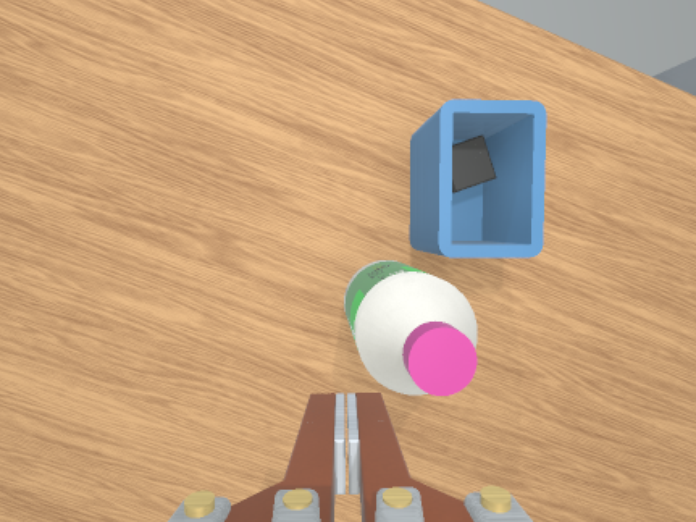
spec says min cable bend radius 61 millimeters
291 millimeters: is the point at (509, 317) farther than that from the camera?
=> Yes
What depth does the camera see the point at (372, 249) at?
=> 351 millimeters
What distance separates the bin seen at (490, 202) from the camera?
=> 337 millimeters
